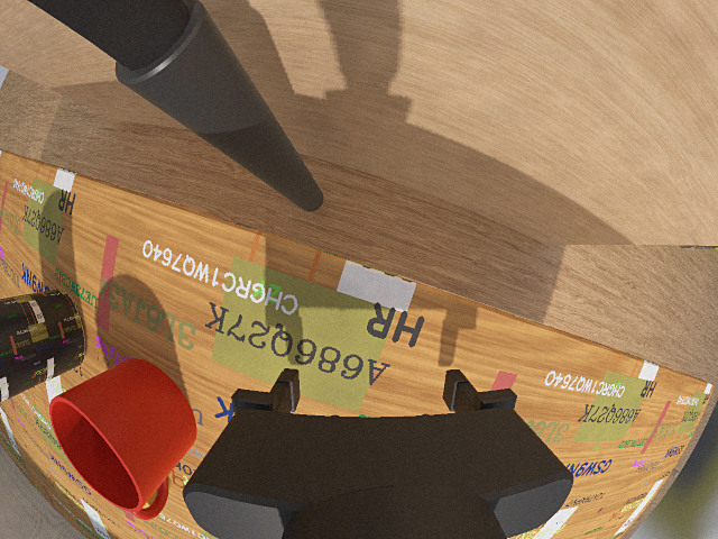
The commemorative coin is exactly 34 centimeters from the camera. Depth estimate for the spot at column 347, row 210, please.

92.1 centimeters

